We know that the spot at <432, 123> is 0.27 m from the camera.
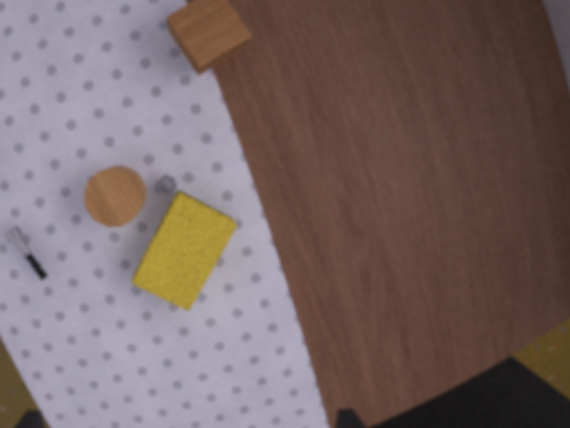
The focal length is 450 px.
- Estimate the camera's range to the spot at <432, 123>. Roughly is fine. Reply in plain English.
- Using the given value, 0.27 m.
